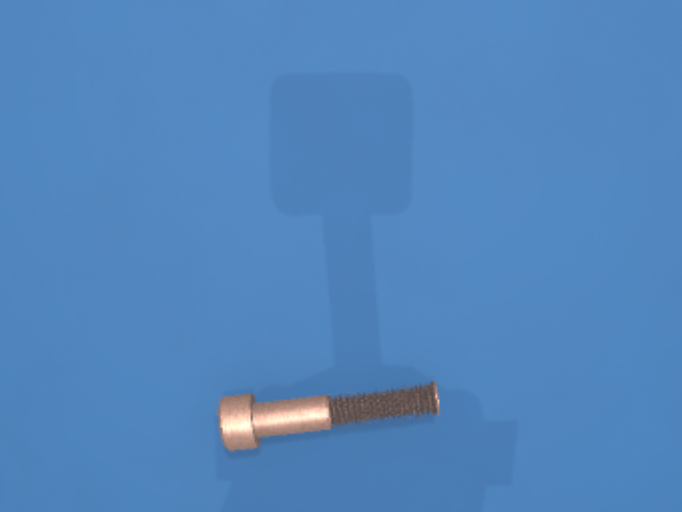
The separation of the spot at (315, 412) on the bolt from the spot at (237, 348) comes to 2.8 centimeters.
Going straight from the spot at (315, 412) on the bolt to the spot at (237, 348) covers 2.8 centimeters.
